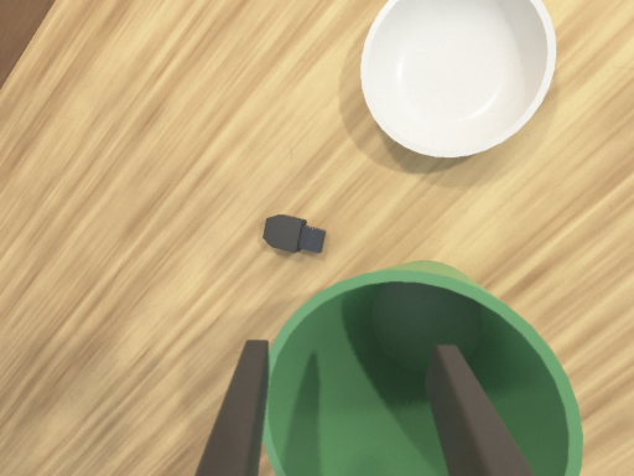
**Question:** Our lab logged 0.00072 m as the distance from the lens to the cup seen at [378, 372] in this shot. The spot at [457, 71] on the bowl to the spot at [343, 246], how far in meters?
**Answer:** 0.099 m

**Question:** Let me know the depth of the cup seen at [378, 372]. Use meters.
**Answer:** It looks closer to 0.208 m, so I'd double-check that 0.00072 m.

